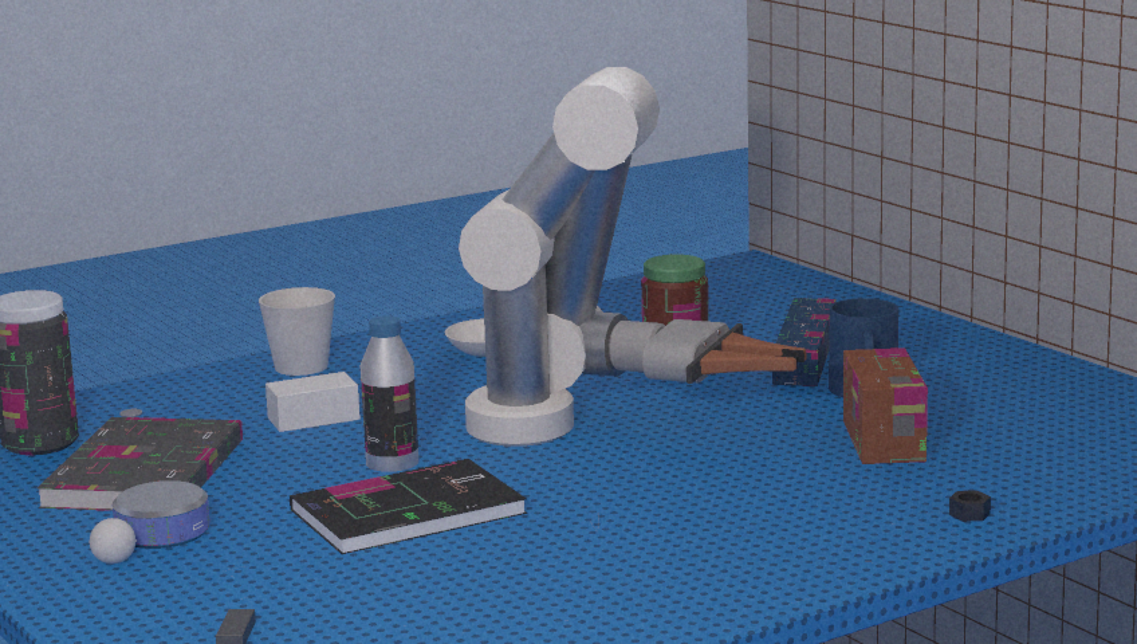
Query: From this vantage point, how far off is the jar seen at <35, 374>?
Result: roughly 2.25m
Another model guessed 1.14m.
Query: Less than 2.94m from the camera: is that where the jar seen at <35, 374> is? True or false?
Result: true
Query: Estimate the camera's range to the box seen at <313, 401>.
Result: roughly 2.33m
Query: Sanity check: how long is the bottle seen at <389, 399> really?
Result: roughly 0.15m
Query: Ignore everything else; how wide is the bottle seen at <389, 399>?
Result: roughly 0.05m
